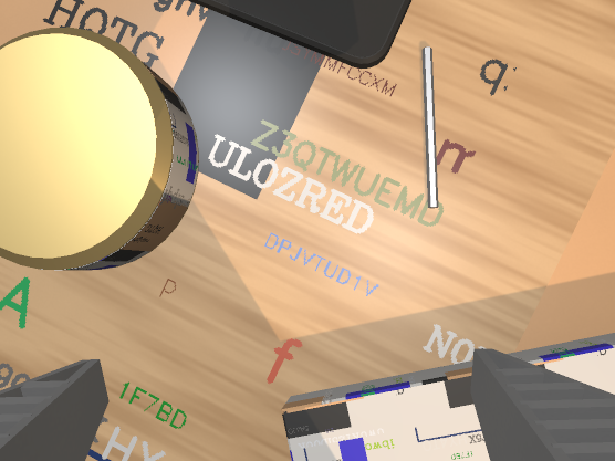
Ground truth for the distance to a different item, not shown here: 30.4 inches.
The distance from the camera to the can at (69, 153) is 7.4 inches.
